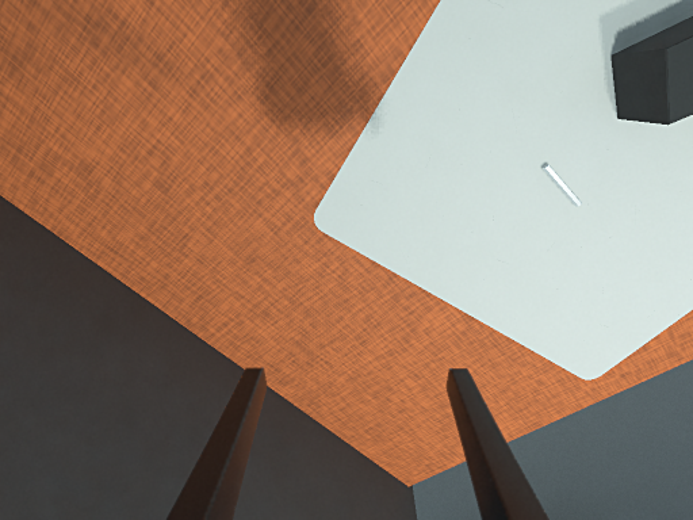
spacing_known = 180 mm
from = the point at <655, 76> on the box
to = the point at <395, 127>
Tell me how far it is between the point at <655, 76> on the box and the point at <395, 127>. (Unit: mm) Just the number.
180
